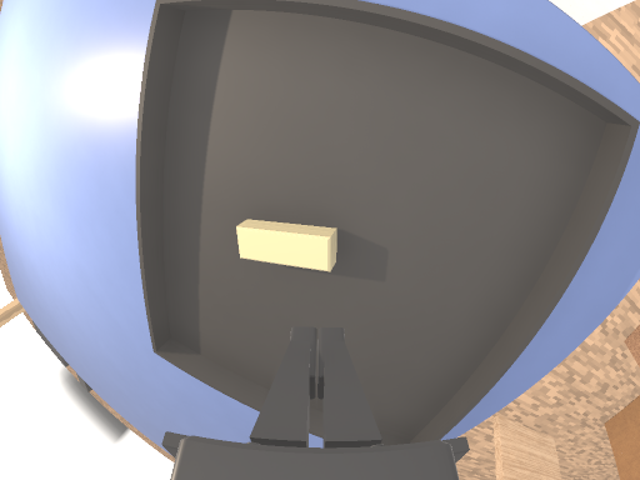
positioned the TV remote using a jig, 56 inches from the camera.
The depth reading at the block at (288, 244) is 7.2 inches.
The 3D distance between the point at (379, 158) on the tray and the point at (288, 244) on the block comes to 2.9 inches.
